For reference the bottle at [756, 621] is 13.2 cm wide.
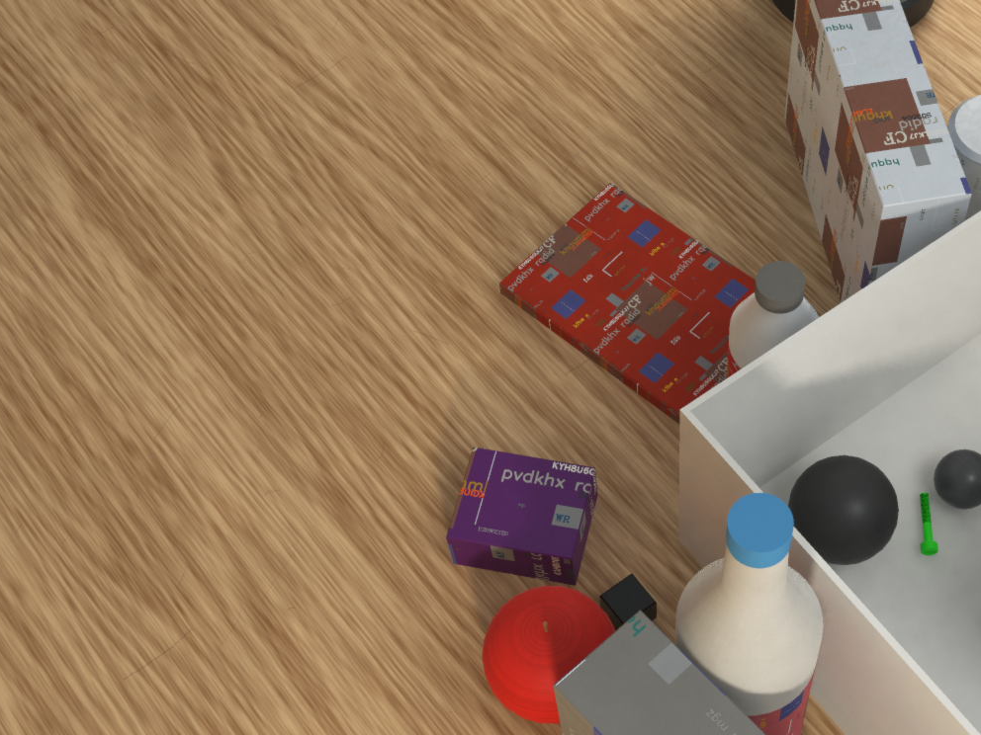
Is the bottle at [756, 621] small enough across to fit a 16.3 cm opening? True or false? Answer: true
